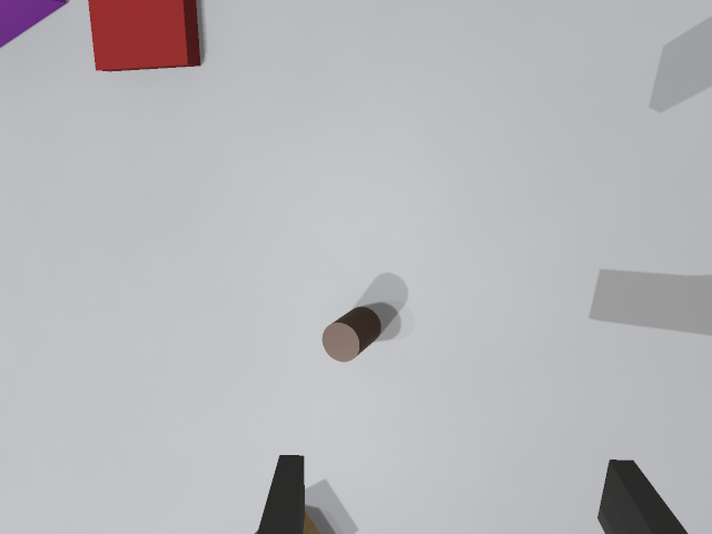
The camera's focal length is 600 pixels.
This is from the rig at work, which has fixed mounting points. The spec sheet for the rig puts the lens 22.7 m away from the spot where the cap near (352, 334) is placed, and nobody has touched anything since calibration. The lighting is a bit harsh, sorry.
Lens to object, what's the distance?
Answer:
Roughly 22.7 centimetres. The 22.7 m figure must have the wrong number or unit.
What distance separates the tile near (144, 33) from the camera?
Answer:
About 25.3 centimetres.
